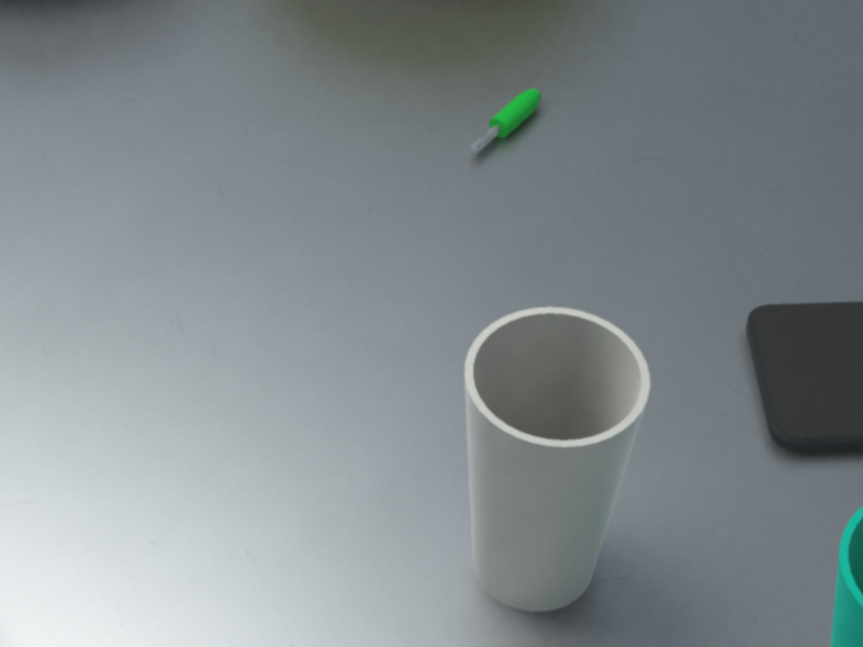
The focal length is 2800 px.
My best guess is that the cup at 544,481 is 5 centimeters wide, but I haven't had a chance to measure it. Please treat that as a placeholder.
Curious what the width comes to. 6 centimeters.
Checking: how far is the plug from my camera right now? 125 centimeters.
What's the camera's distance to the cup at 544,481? 101 centimeters.
